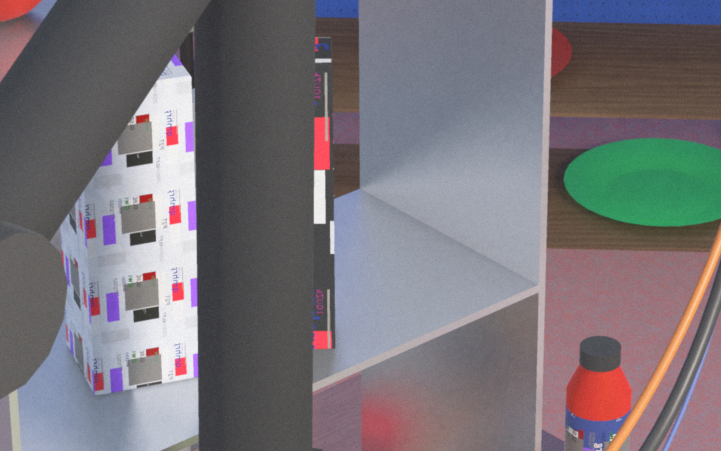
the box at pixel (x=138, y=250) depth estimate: 190 centimeters.
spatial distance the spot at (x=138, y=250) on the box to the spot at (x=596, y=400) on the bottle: 50 centimeters.
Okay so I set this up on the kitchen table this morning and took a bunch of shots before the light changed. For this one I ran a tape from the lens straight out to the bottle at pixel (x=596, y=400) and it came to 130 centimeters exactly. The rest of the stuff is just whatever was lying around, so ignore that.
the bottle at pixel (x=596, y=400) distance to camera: 130 centimeters.
